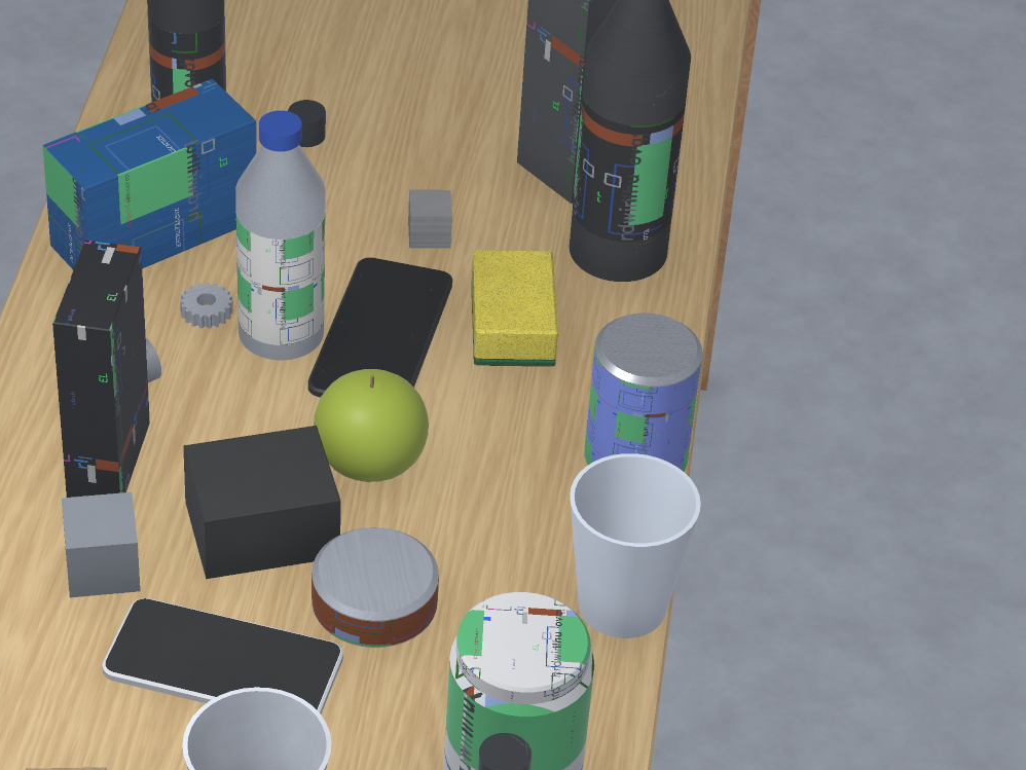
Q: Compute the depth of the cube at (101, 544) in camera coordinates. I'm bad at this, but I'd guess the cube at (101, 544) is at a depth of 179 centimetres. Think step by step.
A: Real size ≈ 6.6 cm
Edge pixels: (97, 496), (105, 593)
Size in the image = sqrt((105 - 97)^2 + (593 - 496)^2) = 97 px
Focal length ≈ 2830 px
Depth = focal length * real size / size in the image = 2830 * 6.6 / 97 = 192.6 cm
